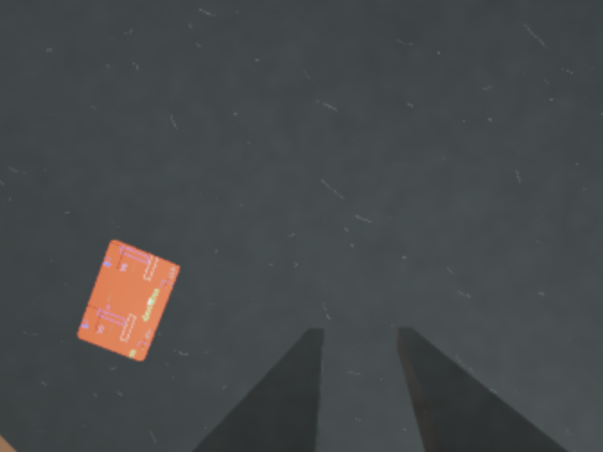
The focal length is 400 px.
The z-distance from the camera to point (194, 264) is 32.1 cm.
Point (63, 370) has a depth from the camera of 34.7 cm.
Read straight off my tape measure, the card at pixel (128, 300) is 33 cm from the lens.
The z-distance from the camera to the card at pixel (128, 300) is 33 cm.
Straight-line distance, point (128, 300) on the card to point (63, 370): 8.2 cm.
